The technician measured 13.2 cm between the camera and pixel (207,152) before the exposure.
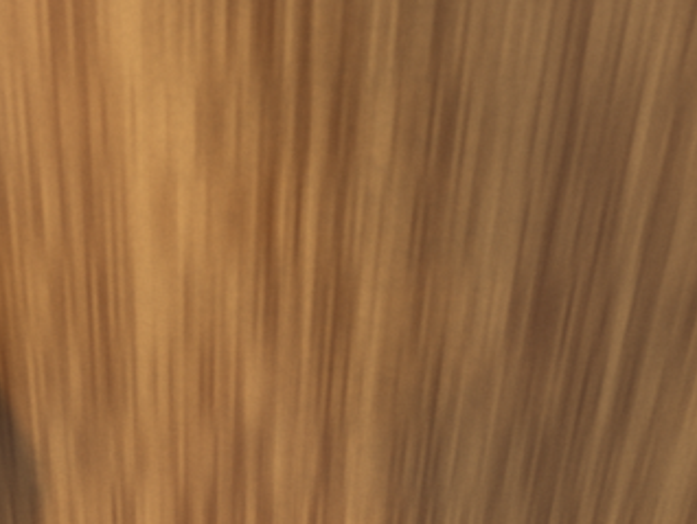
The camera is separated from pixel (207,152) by 13.2 cm.
